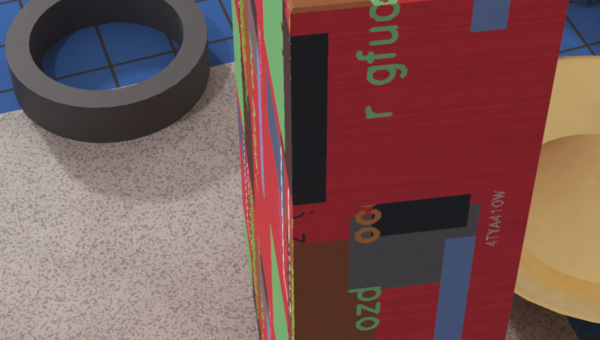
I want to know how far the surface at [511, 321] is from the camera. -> 56.5 cm.
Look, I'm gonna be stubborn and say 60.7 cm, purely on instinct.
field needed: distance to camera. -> It's about 56.5 cm away.
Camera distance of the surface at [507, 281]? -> The camera is 34.9 cm from the surface at [507, 281].
